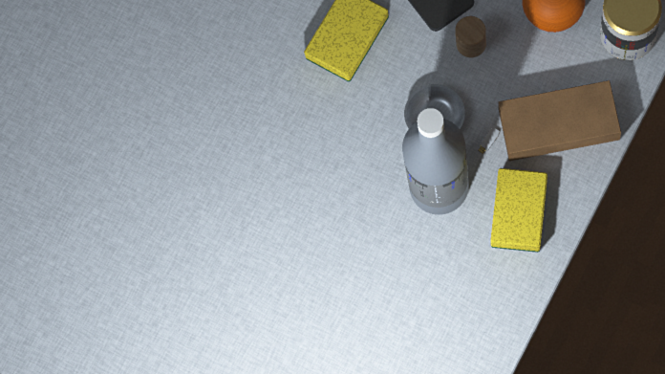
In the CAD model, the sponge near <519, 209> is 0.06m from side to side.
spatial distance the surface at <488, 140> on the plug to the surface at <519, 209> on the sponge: 0.11m
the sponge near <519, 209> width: 0.06m
